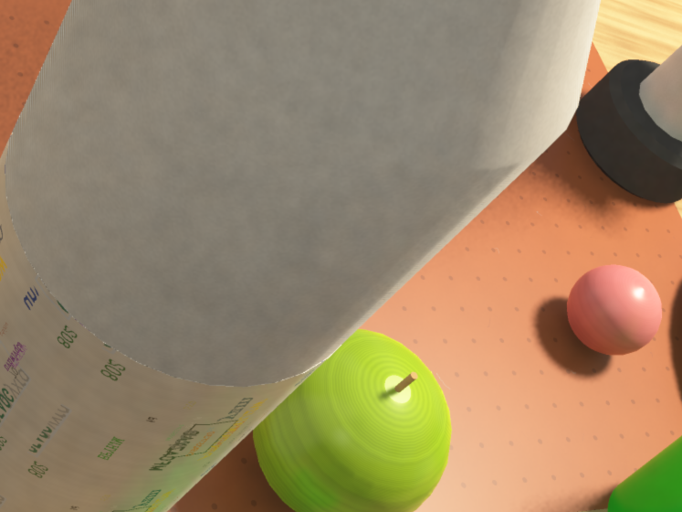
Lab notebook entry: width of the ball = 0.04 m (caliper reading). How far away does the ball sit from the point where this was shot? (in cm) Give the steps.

Physical size ≈ 4.0 cm (from the question)
Edges: (567, 310), (661, 310)
Size in the image = 661 − 567 = 94 px
Focal length ≈ 1120 px
Depth = focal length × physical size ÷ size in the image = 1120 × 4.0 ÷ 94 = 47.7 cm
